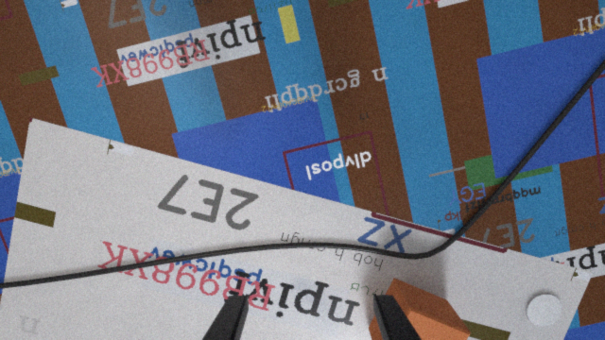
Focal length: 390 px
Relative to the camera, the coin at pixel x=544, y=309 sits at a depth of 23 cm.
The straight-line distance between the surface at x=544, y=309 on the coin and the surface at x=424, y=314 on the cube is 9 cm.
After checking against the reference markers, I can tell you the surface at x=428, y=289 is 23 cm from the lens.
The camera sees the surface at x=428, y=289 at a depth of 23 cm.
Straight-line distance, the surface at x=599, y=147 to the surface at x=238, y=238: 21 cm.
